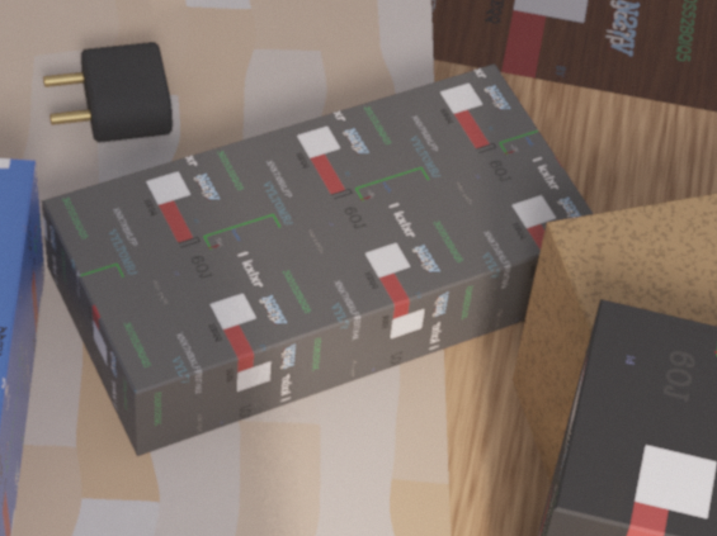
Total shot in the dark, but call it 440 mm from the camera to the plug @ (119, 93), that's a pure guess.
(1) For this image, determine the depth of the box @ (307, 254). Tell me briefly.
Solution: Maybe 724 mm.
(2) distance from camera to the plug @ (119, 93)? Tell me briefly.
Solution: Approximately 786 mm.
